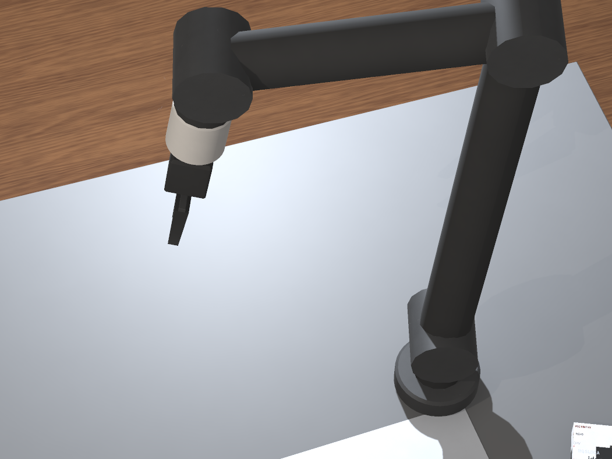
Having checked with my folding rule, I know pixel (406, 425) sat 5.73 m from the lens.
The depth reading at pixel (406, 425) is 5.73 m.
